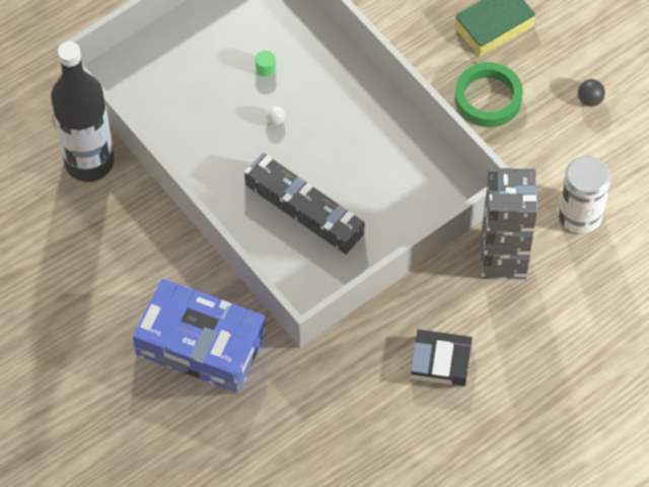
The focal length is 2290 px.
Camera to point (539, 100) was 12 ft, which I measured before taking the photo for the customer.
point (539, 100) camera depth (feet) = 12
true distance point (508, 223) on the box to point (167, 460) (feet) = 2
